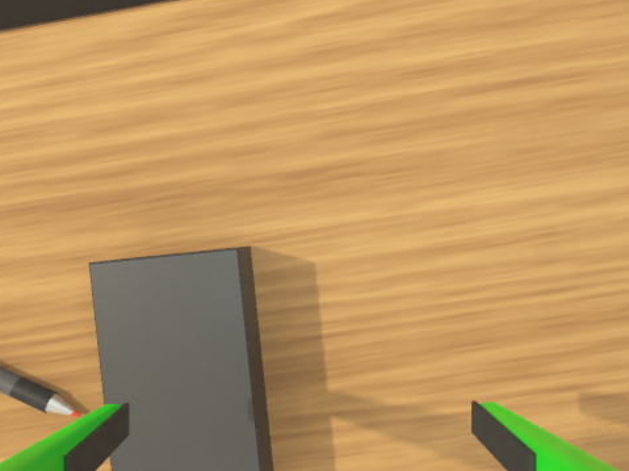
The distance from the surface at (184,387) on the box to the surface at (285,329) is 53 mm.
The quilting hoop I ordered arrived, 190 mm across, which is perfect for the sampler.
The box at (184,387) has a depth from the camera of 204 mm.
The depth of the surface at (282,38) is 239 mm.
